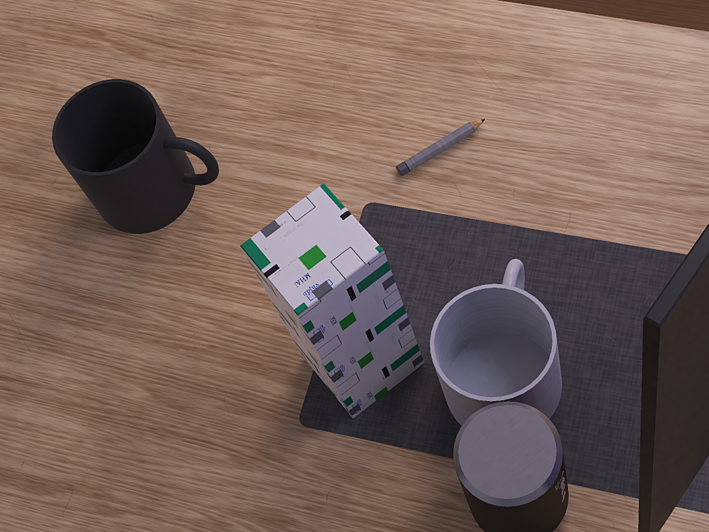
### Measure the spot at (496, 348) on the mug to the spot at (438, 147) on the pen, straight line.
189 mm.

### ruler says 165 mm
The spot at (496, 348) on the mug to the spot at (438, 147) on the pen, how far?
165 mm.

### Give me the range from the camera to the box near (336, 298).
788 mm.

